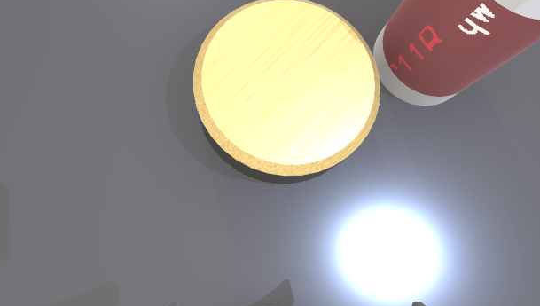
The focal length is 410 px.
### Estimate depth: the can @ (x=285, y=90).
0.181 m

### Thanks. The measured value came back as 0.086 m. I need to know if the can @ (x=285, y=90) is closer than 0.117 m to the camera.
Yes

